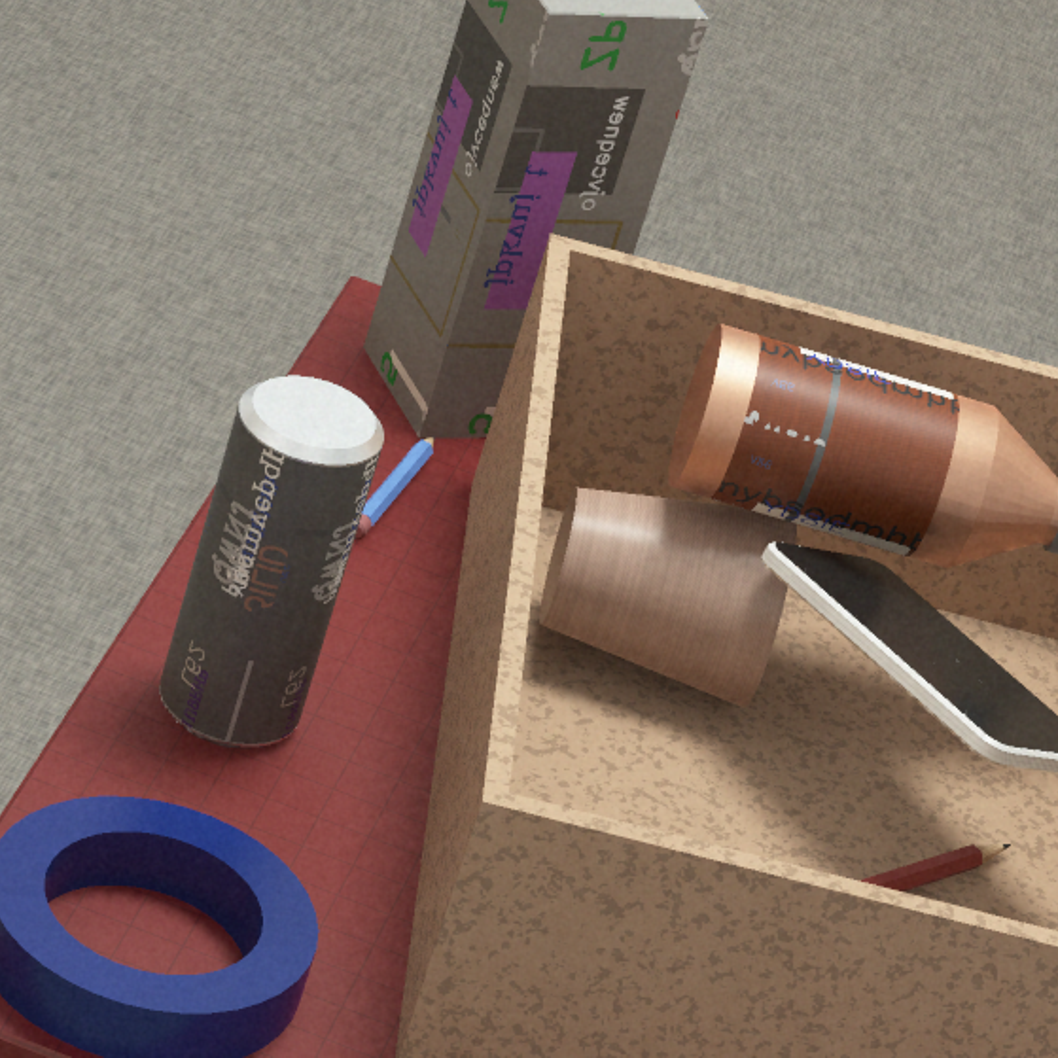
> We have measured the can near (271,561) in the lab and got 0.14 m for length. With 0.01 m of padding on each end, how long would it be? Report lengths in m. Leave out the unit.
0.16
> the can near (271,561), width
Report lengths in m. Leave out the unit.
0.05
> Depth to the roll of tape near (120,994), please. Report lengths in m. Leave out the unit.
1.78
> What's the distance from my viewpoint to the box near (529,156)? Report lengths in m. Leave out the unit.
2.1
